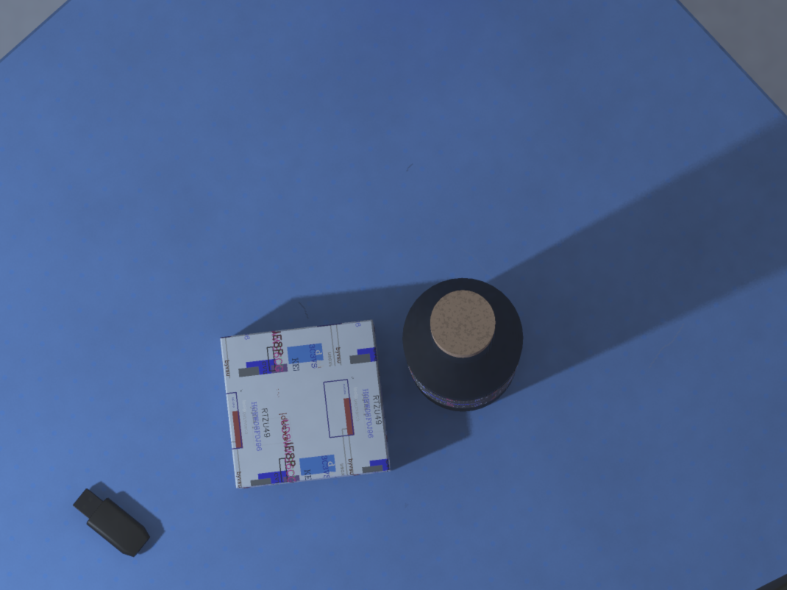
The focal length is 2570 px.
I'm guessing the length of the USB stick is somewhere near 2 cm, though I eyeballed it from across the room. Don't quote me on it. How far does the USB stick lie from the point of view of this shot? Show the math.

Actual size: about 4.4 cm
Opposite edges: (79, 496), (141, 546)
Size in pixels = sqrt((141 - 79)^2 + (546 - 496)^2) = 80 px
Distance = focal length * actual size / size in pixels = 2570 * 4.4 / 80 = 141.4 cm
